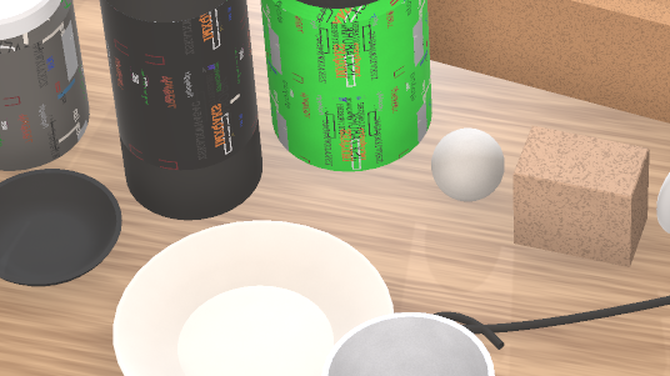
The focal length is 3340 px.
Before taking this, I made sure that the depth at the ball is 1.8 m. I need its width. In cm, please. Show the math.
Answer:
Distance from the camera ≈ 180.0 cm (from the question)
Opposite edges: (431, 164), (504, 164)
Apparent size = 504 - 431 = 73 px
Physical size = distance from the camera * apparent size / focal length = 180.0 * 73 / 3340 = 3.9 cm
